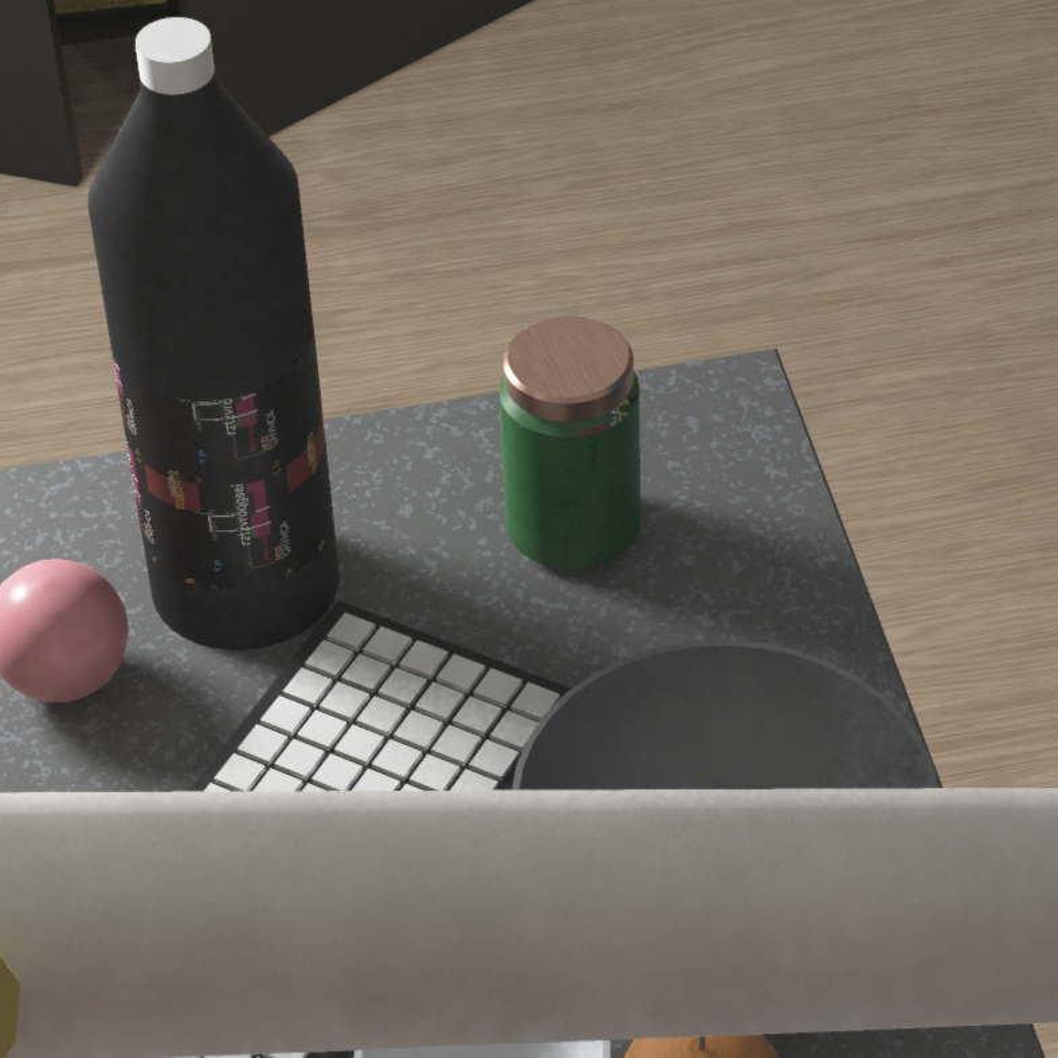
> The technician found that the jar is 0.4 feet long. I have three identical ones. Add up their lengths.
1.2 feet.
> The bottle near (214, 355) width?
0.3 feet.
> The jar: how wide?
0.2 feet.
